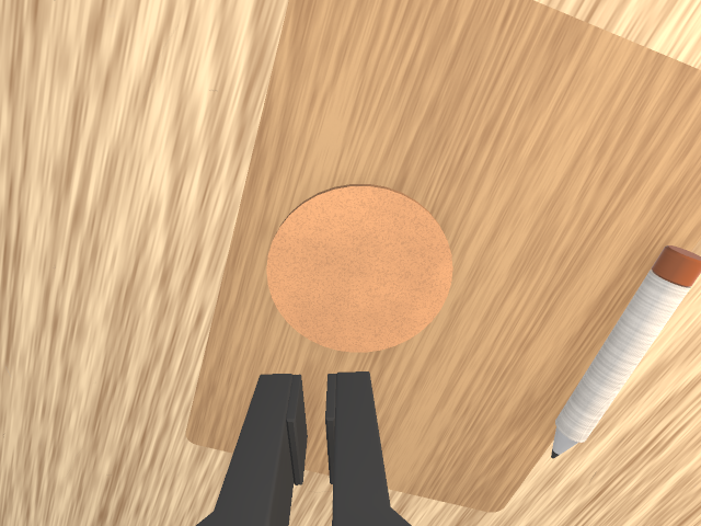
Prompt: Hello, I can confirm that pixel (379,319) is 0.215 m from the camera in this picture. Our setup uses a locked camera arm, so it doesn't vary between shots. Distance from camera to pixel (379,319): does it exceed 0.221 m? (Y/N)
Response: N

